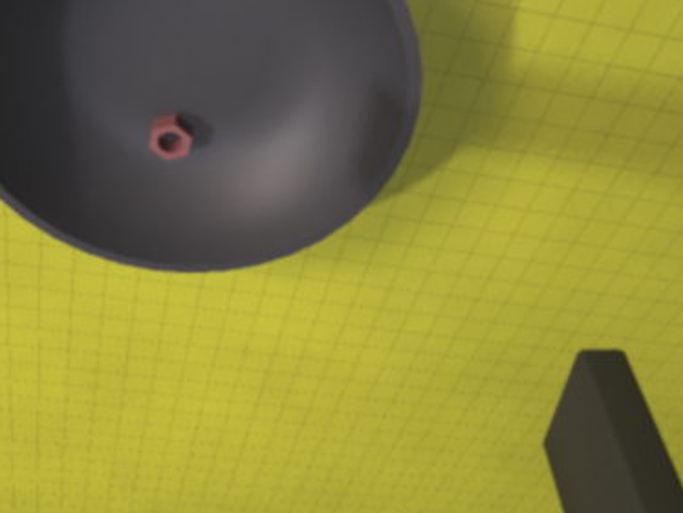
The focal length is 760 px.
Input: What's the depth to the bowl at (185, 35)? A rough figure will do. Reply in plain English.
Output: Roughly 0.17 metres.
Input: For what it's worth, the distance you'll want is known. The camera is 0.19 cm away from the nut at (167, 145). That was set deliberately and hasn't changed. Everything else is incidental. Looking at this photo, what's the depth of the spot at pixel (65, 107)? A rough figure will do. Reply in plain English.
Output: 0.18 metres or so.
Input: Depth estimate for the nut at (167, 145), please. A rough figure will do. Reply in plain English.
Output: Roughly 0.19 metres. The 0.19 cm figure must have the wrong number or unit.
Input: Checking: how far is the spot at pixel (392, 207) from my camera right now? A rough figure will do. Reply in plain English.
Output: Its depth is about 0.22 metres.
